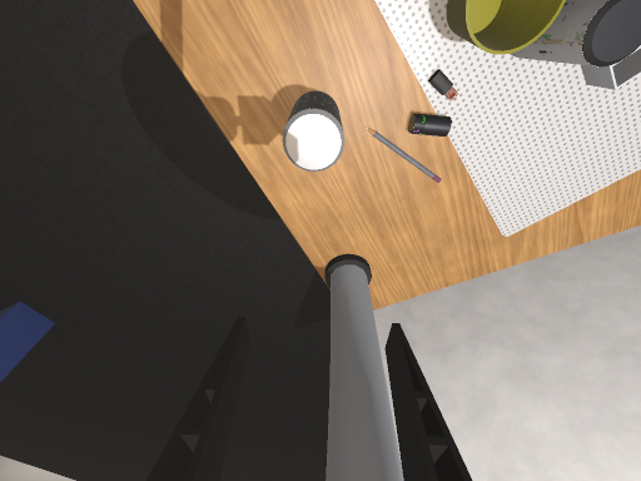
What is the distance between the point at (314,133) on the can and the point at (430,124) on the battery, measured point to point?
17.9 centimeters.
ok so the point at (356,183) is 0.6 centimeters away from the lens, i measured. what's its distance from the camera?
Roughly 45.8 centimeters. The 0.6 centimeters figure must have the wrong number or unit.
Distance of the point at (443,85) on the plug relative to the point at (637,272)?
50.4 centimeters.
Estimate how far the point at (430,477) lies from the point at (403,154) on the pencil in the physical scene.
40.8 centimeters.
